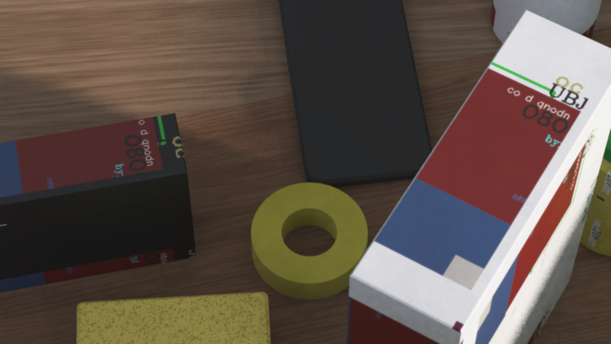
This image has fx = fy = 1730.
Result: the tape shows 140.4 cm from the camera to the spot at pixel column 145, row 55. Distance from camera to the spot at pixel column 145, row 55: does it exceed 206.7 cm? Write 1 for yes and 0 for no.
0
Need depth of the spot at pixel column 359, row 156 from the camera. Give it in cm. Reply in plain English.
The distance from the camera to the spot at pixel column 359, row 156 is 133.8 cm.
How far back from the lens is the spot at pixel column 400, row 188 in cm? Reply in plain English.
The spot at pixel column 400, row 188 has a depth from the camera of 133.5 cm.
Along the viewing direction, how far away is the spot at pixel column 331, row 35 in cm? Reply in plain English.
The spot at pixel column 331, row 35 has a depth from the camera of 140.1 cm.
